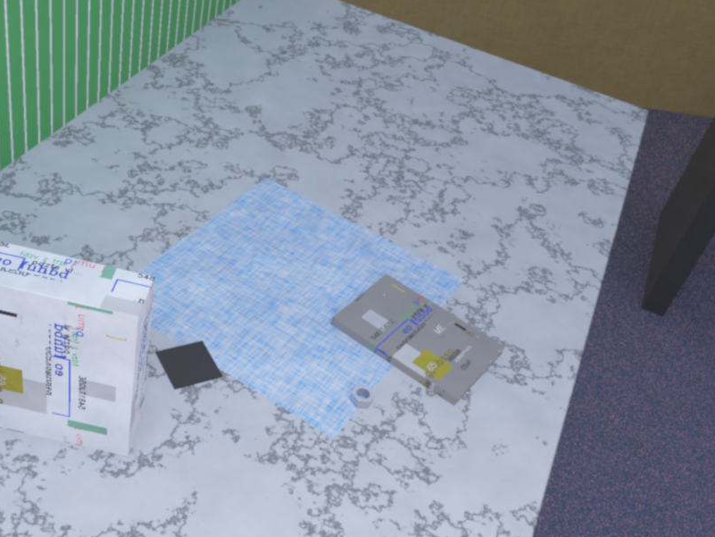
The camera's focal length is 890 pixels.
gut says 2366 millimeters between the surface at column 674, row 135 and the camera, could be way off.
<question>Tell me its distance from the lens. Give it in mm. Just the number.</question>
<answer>3903</answer>
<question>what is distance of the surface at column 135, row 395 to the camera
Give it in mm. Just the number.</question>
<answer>903</answer>
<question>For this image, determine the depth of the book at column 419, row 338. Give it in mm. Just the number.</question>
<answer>1179</answer>
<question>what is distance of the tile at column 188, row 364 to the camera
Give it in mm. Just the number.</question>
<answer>1063</answer>
